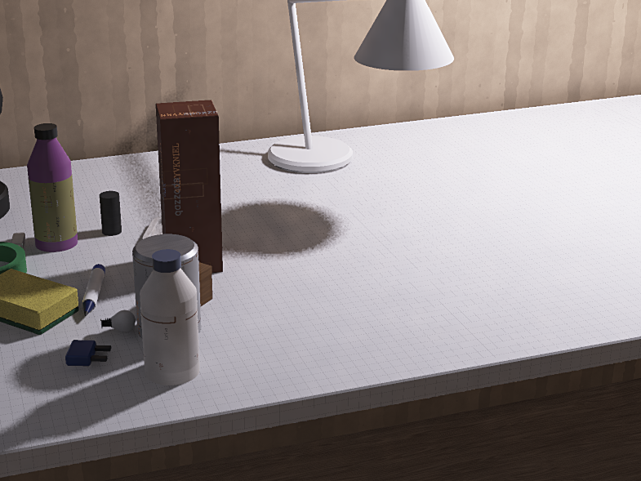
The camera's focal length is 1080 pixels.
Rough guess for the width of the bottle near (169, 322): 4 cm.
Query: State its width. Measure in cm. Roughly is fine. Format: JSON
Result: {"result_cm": 6}
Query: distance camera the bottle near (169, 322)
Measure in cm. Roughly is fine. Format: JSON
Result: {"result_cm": 113}
